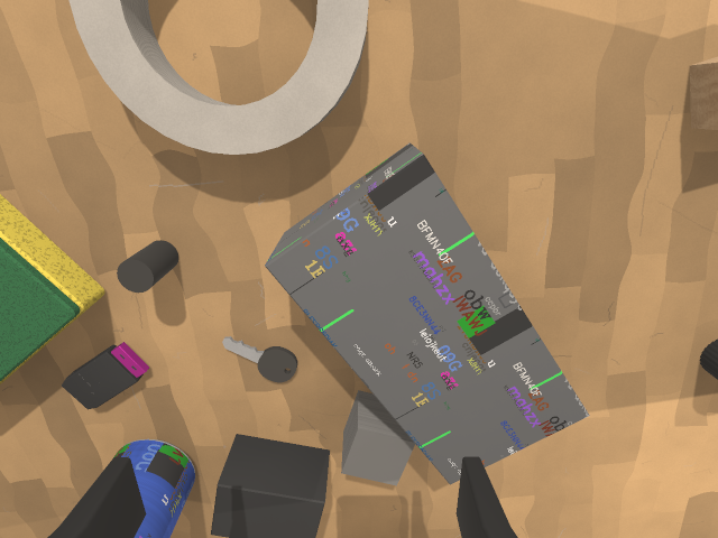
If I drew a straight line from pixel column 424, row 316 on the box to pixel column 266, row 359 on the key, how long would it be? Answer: 0.109 m
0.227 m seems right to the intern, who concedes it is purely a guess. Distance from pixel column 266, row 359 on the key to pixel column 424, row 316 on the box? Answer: 0.109 m
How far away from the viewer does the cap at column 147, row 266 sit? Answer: 0.196 m
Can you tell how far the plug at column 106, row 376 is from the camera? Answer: 0.244 m
